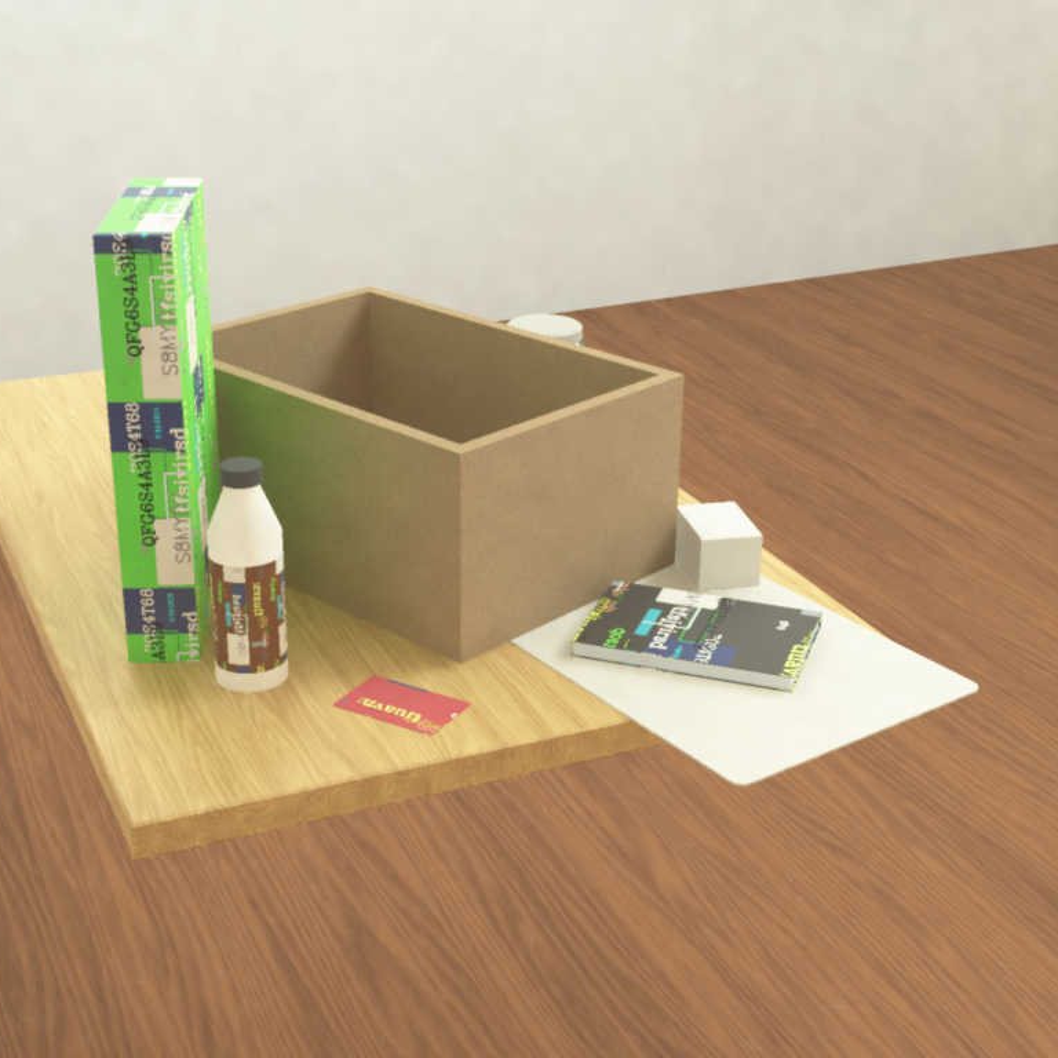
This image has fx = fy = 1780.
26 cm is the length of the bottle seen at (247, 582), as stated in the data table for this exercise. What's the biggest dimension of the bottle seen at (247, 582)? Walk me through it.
Actual size = 26.0 cm (from the question)
No estimate is needed, so the answer is 26.0 cm.
